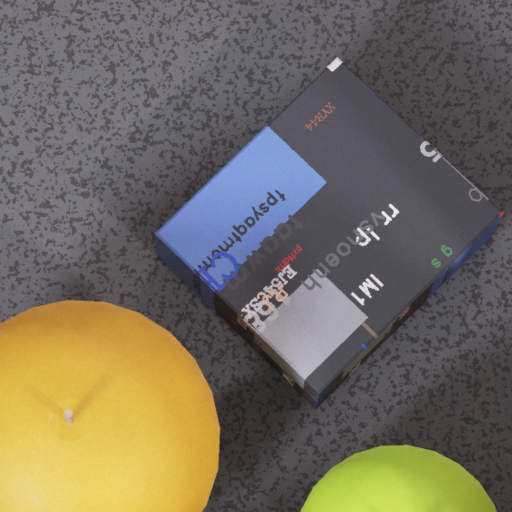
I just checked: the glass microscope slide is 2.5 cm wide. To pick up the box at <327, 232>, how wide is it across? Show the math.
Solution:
Depth ≈ 73.6 cm
Edge pixels: (231, 326), (421, 137)
Size in pixels = √((421 − 231)² + (326 − 137)²) = 268 px
Focal length ≈ 2400 px
True size = depth × size in pixels ÷ focal length = 73.6 × 268 ÷ 2400 = 8.2 cm
